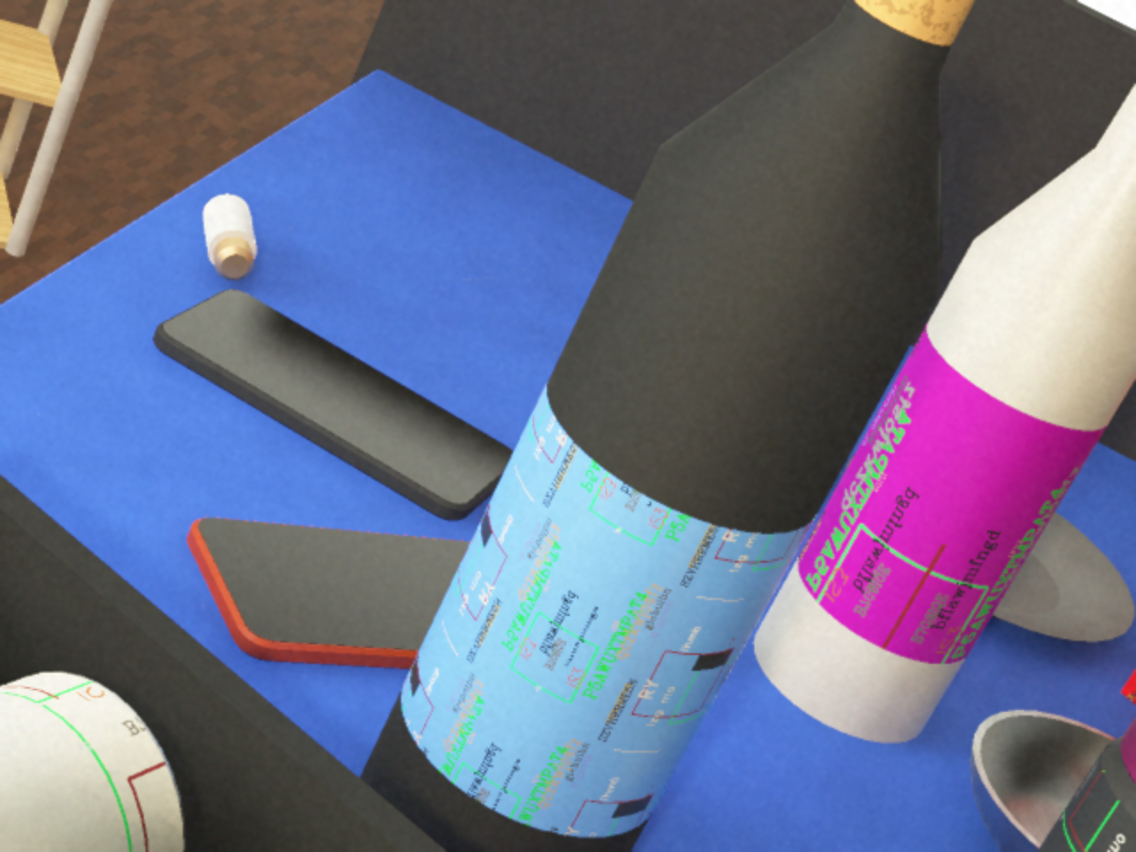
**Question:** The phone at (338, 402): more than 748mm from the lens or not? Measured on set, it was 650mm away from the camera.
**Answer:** no

